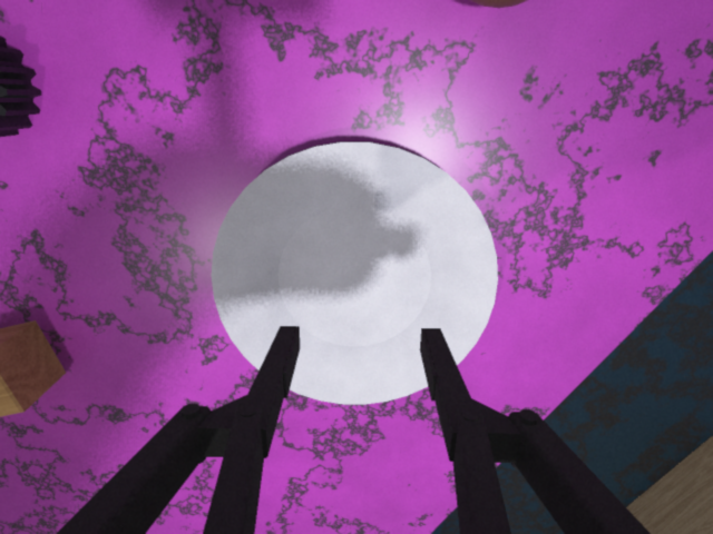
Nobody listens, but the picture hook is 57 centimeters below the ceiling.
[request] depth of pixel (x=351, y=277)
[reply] It's roughly 25 centimeters from the lens.
